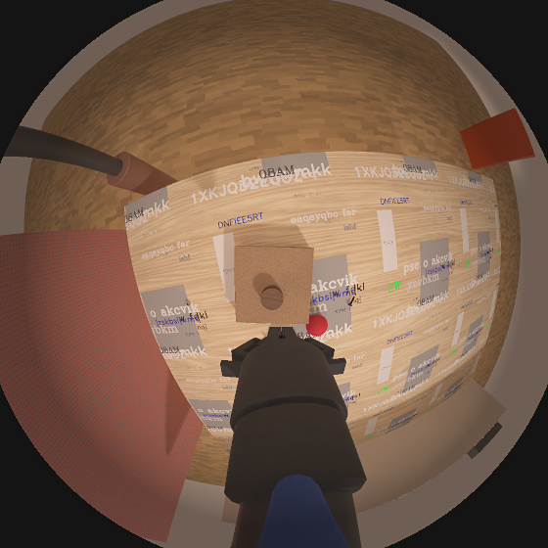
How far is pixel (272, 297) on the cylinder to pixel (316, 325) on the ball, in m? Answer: Roughly 0.1 meters
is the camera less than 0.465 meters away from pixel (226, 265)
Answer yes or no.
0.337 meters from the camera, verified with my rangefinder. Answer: Yes
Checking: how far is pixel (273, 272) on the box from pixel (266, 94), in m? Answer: Roughly 1.389 meters
